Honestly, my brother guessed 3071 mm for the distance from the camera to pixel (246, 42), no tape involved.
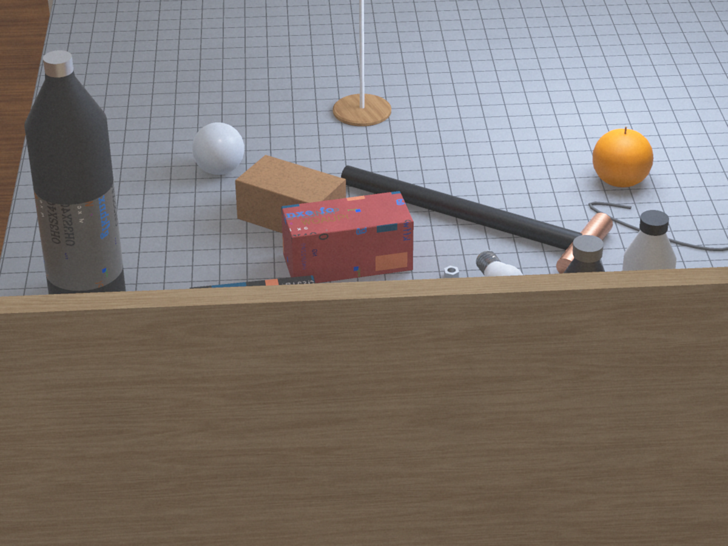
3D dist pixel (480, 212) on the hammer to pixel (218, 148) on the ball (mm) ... 343
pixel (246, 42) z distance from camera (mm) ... 2418
